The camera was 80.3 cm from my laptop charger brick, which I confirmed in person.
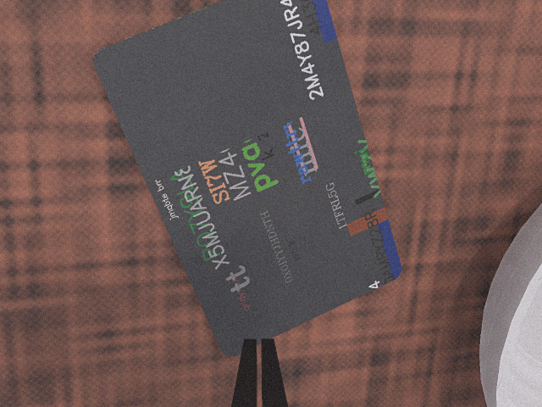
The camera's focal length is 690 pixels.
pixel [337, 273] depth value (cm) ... 18.3
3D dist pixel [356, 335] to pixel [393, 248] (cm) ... 2.8
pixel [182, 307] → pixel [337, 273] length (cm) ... 4.2
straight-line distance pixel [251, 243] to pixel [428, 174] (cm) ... 5.1
